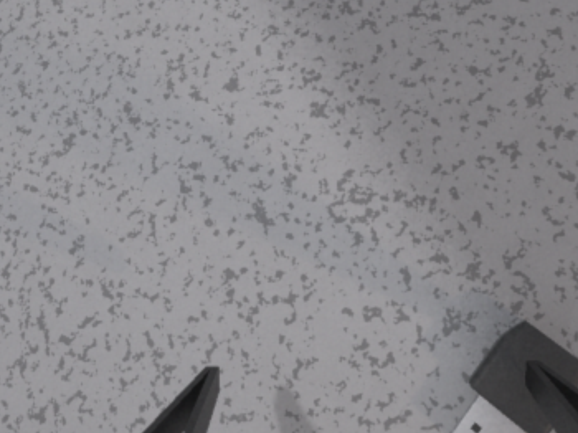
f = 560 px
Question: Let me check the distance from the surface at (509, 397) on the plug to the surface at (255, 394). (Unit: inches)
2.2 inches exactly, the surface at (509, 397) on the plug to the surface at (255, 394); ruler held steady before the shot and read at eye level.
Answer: 2.2 inches

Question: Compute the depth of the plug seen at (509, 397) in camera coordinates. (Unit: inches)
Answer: 4.4 inches

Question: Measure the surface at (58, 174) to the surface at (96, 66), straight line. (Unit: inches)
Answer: 1.3 inches

